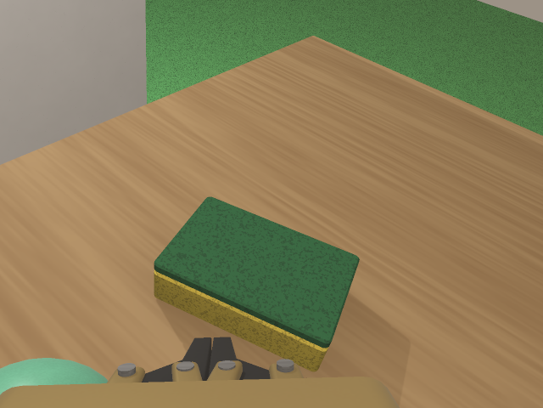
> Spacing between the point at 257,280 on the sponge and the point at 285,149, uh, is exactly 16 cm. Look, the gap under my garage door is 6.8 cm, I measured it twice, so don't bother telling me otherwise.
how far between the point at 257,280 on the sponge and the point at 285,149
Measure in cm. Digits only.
16
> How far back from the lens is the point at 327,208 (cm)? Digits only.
31.8
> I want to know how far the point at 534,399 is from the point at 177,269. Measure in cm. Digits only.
18.8
